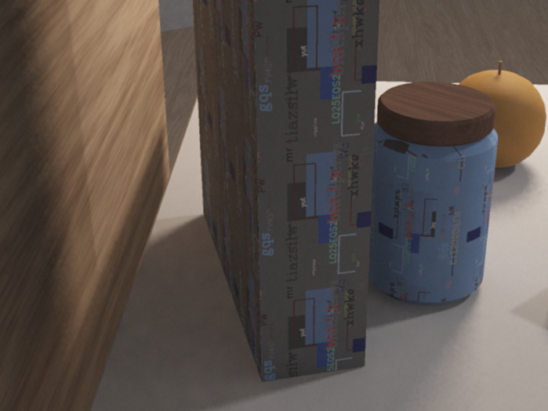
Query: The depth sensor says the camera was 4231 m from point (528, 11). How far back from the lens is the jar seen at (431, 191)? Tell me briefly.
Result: It's roughly 543 millimeters from the lens.
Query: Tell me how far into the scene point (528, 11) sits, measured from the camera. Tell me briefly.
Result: 4231 m can't be right. It looks like about 4231 millimeters.
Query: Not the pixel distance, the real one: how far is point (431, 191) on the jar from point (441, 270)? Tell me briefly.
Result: It comes to 51 millimeters.
